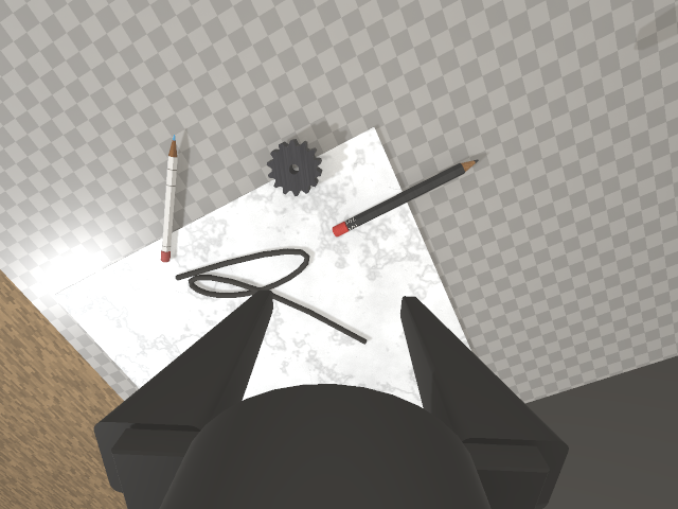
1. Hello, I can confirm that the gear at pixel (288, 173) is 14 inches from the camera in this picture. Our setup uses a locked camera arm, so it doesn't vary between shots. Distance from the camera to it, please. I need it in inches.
14 inches
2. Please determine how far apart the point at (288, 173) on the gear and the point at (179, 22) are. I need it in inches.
approximately 6.9 inches
